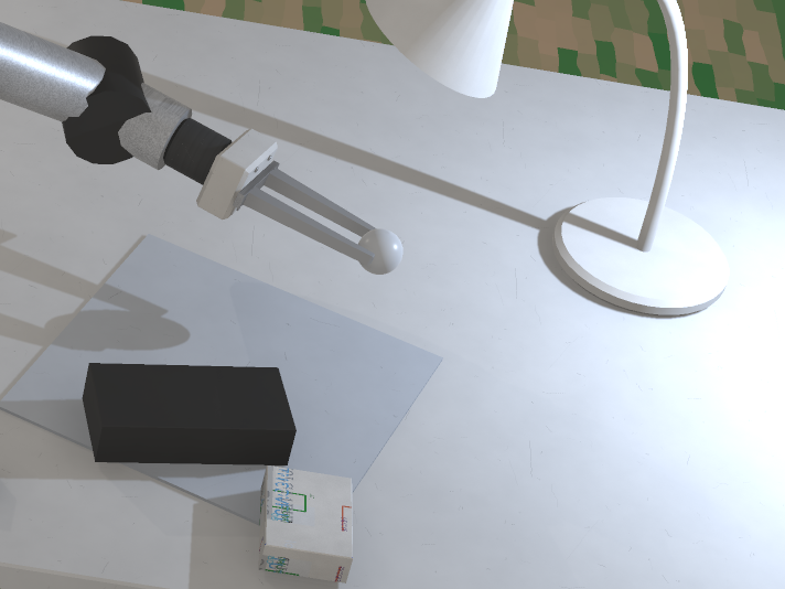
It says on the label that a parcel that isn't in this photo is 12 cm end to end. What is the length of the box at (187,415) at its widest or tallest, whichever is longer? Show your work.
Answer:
Distance: about 208.9 cm
Opposite edges: (85, 412), (291, 416)
Apparent size = sqrt((291 - 85)^2 + (416 - 412)^2) = 206 px
Focal length: about 2670 px
Real size = distance * apparent size / focal length = 208.9 * 206 / 2670 = 16.1 cm
